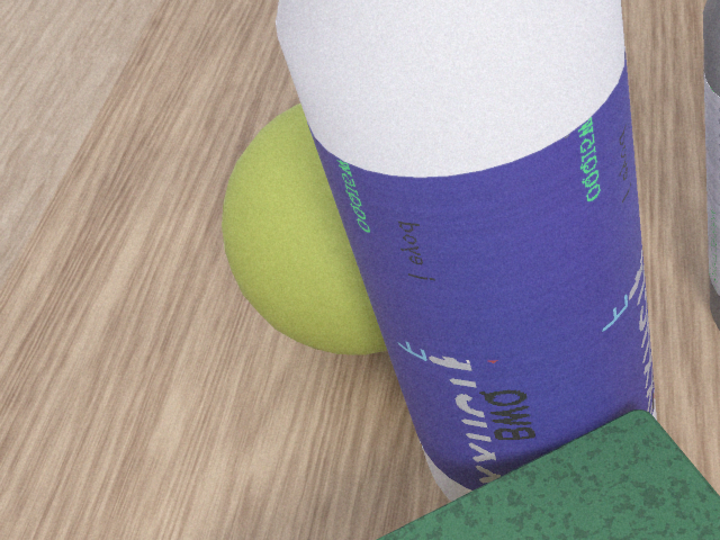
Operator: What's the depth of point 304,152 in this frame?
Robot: Maybe 28.3 cm.
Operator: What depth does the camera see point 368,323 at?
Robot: Roughly 28.6 cm.
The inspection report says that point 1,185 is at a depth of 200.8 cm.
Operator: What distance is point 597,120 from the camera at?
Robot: It's 19.3 cm away.
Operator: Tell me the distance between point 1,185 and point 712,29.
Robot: It comes to 193.4 cm.
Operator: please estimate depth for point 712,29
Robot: That's 23.8 cm.
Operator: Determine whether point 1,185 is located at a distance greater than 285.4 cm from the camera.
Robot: Nope
